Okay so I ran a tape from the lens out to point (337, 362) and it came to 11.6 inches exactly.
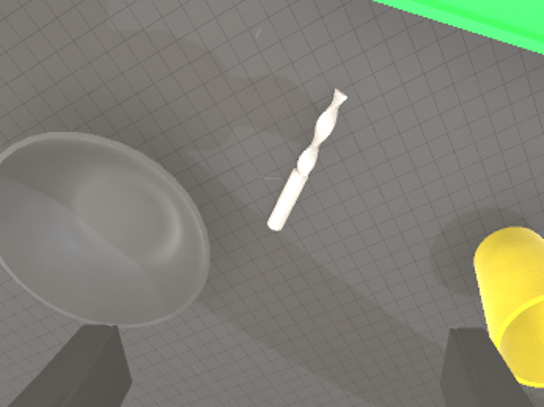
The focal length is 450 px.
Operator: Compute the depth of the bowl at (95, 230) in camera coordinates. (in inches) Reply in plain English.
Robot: Depth: 10.6 inches.
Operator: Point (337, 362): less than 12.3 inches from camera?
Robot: Yes
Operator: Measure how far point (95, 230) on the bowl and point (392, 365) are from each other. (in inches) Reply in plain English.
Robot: It comes to 8 inches.
